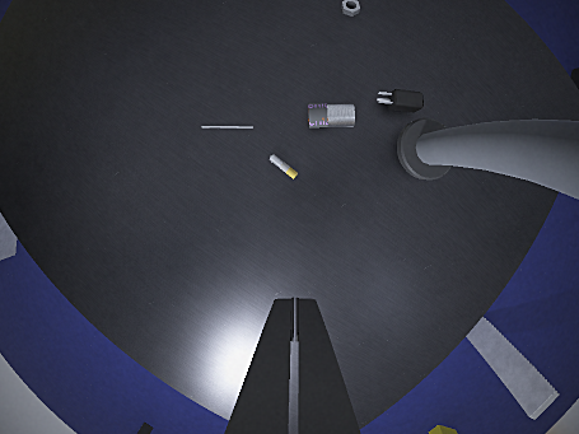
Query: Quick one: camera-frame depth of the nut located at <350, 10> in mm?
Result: about 313 mm
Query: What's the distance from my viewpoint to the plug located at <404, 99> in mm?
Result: about 311 mm
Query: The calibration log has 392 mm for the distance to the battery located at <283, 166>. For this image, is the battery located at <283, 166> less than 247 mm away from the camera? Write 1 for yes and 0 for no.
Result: 0
